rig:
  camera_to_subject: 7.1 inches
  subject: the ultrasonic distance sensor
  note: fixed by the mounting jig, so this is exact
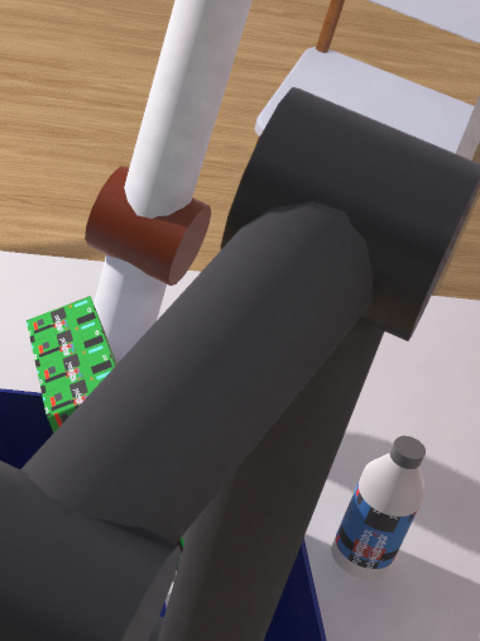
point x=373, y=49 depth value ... 173.7 inches.
